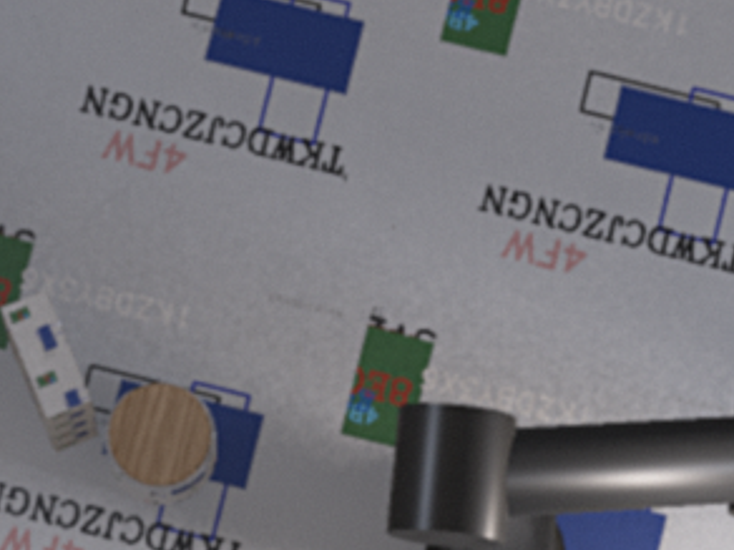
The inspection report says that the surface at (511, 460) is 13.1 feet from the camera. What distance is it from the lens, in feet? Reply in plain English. Along the camera's viewing axis, the surface at (511, 460) is 13.1 feet out.
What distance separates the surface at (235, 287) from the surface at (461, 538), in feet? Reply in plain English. Measured point to point, the surface at (235, 287) and the surface at (461, 538) are 1.8 feet apart.
